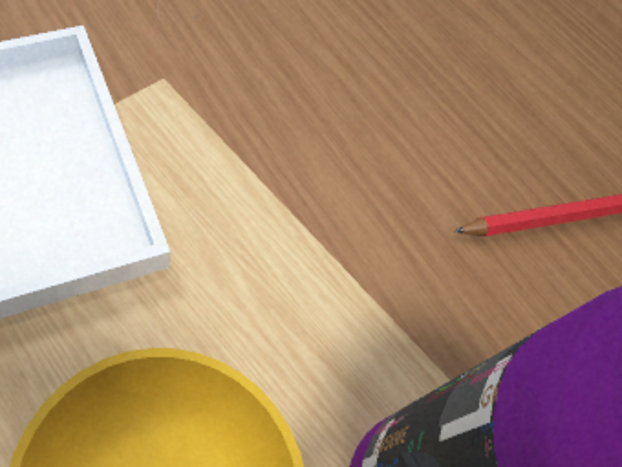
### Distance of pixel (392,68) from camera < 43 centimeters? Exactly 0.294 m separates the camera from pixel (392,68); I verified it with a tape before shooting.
yes

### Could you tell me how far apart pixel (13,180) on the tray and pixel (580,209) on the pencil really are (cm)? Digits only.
23.3

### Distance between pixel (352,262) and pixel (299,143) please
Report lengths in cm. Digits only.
6.1

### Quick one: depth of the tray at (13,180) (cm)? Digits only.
21.2

